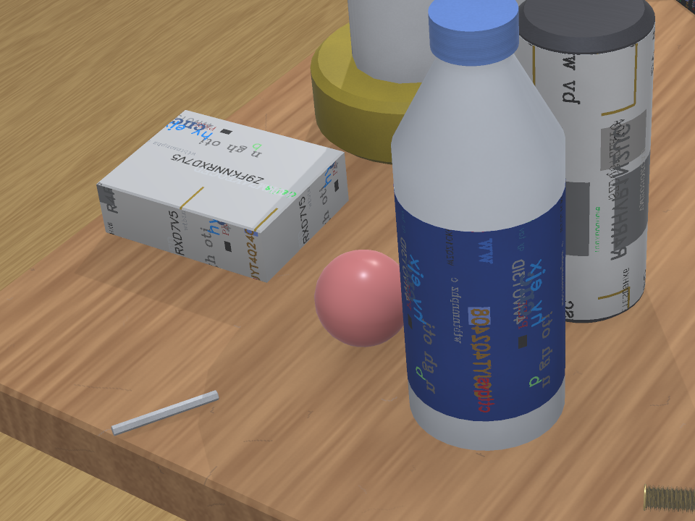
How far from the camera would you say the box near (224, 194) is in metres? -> 0.733 m
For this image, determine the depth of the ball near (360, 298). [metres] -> 0.66 m
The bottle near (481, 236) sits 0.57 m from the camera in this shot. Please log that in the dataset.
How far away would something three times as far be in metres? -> 1.71 m
